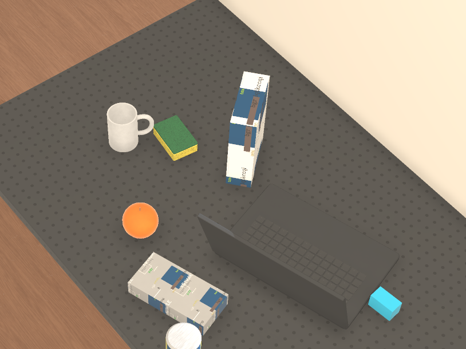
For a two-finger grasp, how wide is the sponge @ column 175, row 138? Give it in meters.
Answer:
The width of the sponge @ column 175, row 138 is 0.07 m.
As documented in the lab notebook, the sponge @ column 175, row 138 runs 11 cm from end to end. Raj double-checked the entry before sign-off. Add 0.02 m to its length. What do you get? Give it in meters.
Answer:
That comes to 0.13 m.
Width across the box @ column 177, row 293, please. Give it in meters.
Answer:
Edge to edge, the box @ column 177, row 293 spans 0.11 m.
